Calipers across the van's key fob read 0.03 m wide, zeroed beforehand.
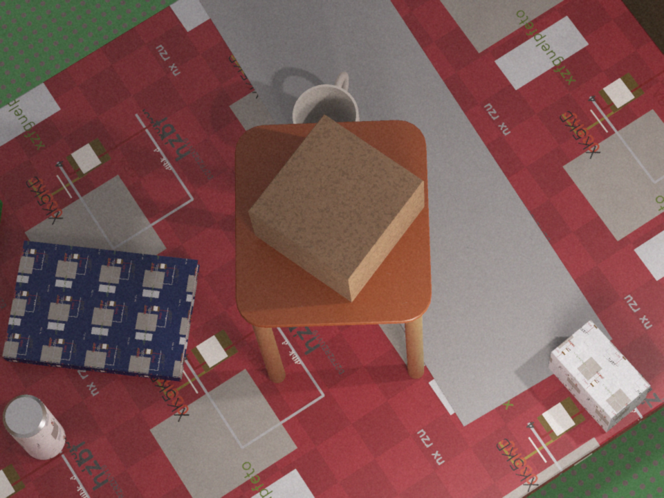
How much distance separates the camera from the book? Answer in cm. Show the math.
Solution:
Actual size ≈ 15.9 cm
Endpoints: (94, 370), (108, 249)
Size in the image = √((108 - 94)² + (370 - 249)²) = 122 px
Focal length ≈ 2020 px
Depth = focal length · actual size / size in the image = 2020 · 15.9 / 122 = 263.3 cm
